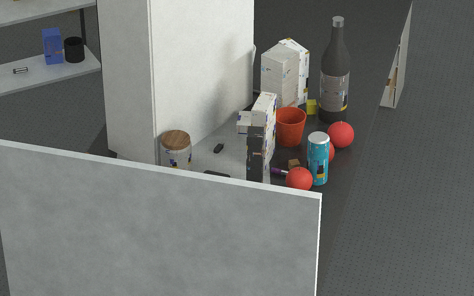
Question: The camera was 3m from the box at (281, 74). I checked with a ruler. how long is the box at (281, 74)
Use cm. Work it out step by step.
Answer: Distance from the camera = 300.0 cm, as given
Endpoints: (278, 108), (280, 44)
Size in the image = √((280 − 278)² + (108 − 44)²) = 64 px
Focal length ≈ 1130 px
Actual size = distance from the camera × size in the image ÷ focal length = 300.0 × 64 ÷ 1130 = 17.0 cm
